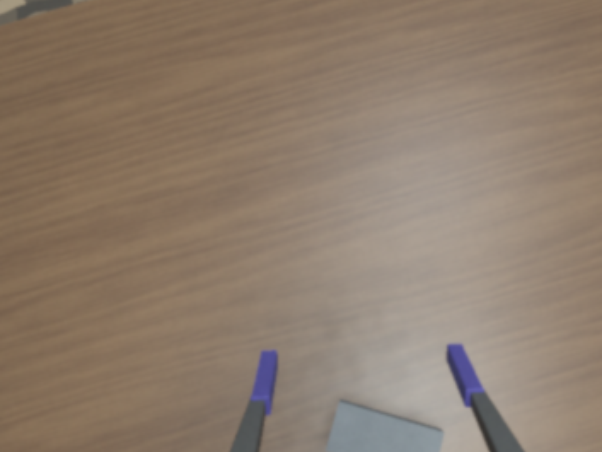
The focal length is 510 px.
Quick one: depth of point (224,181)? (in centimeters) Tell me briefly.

Maybe 40.1 cm.

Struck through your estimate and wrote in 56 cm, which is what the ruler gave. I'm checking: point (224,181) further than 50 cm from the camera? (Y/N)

Y.

